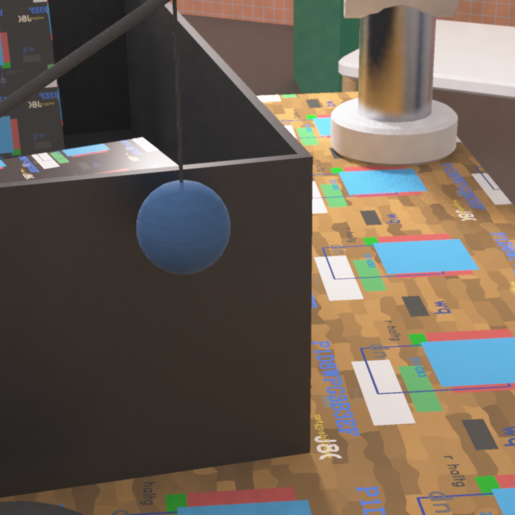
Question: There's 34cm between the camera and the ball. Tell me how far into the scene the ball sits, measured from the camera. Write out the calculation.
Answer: Depth = 34.0 cm (given)
There's nothing to calculate: the depth is 34.0 cm.
